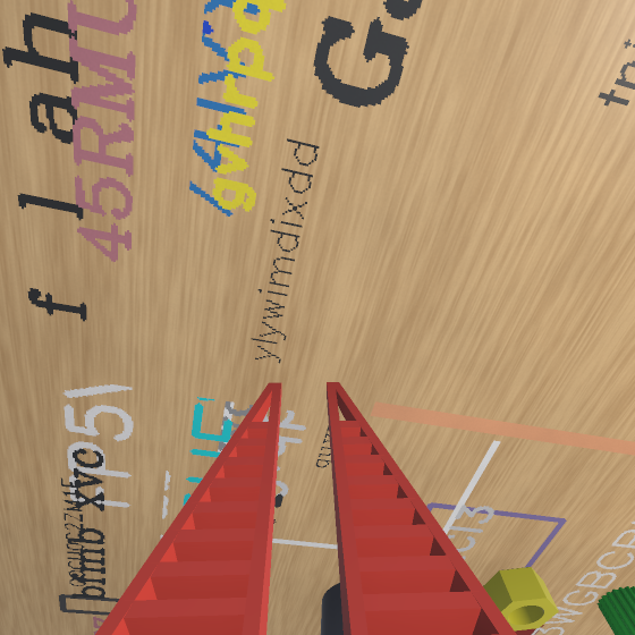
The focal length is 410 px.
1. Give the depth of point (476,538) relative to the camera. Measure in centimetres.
22.4 cm
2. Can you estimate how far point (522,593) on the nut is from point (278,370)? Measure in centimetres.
19.3 cm
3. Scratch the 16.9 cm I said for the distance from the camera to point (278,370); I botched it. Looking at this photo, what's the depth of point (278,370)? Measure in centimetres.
16.6 cm
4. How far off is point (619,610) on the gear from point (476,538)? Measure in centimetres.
11.2 cm
